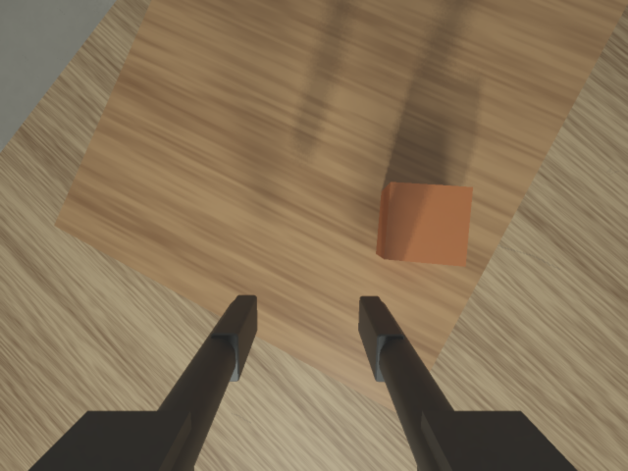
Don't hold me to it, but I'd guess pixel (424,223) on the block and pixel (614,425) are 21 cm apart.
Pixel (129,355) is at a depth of 19 cm.
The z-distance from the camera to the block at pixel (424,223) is 13 cm.
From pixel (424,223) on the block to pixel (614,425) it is 17 cm.
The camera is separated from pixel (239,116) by 18 cm.
